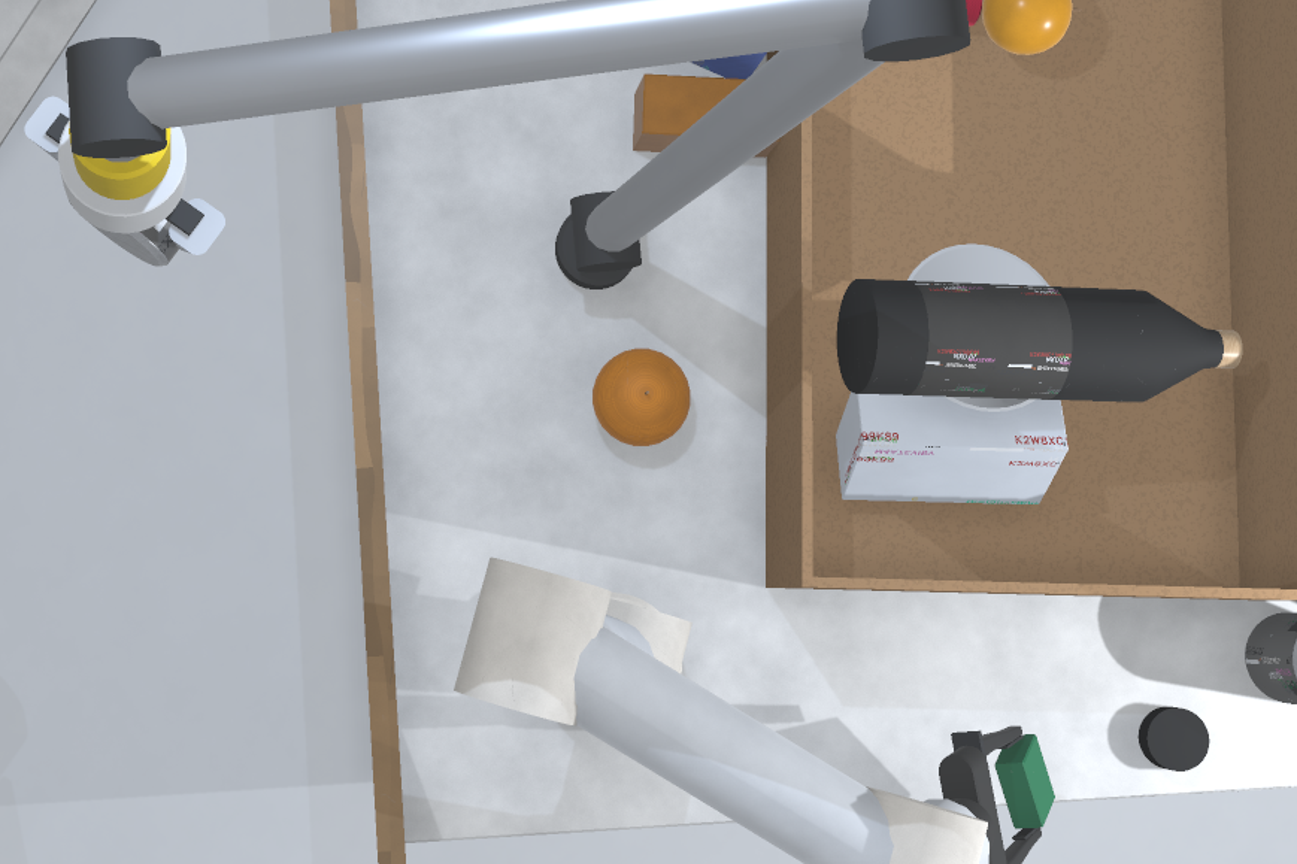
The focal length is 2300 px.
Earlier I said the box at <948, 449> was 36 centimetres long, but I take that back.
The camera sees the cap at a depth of 187 centimetres.
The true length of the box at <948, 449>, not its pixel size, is 18 centimetres.
